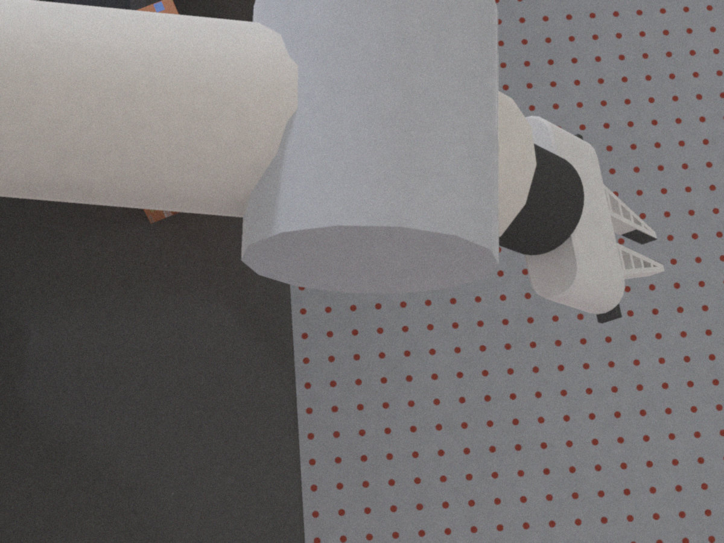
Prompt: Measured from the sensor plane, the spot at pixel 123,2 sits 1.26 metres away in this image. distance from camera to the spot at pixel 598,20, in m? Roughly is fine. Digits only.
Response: 2.45

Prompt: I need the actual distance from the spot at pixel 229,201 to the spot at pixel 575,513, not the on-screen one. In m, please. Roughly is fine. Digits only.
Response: 1.66

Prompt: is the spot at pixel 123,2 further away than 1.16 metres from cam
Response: yes

